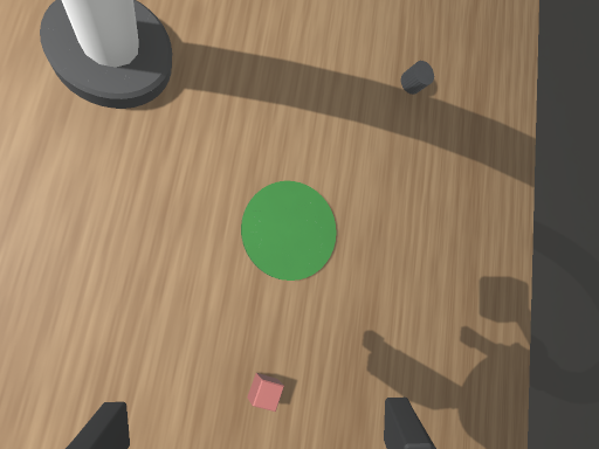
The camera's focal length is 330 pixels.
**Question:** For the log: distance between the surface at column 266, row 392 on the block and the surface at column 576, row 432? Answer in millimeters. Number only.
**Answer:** 2102

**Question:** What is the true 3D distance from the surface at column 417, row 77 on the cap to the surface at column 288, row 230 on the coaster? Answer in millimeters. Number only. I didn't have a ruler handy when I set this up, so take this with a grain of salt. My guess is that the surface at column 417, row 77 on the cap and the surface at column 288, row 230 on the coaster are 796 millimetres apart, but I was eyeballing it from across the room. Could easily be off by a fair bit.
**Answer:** 224

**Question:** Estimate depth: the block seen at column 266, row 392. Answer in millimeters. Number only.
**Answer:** 270

